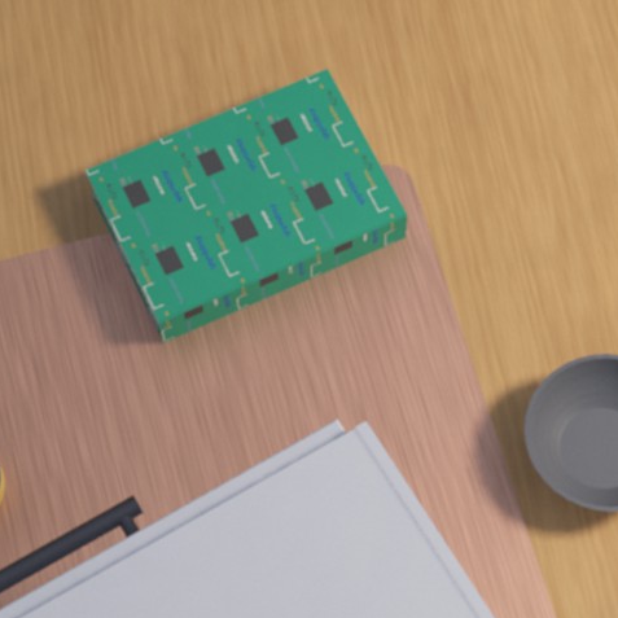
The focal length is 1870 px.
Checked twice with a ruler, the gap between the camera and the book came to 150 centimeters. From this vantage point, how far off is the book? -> 150 centimeters
